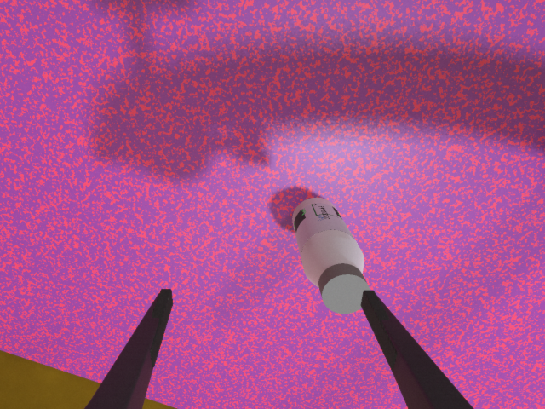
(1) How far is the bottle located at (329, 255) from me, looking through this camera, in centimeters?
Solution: 22.9
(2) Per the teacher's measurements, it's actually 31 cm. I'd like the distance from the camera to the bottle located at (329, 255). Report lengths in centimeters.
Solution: 31
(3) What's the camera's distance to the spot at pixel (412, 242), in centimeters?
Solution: 46
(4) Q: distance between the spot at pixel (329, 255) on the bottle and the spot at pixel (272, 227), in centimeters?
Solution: 14.5
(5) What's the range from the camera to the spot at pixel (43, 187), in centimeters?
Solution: 40.9
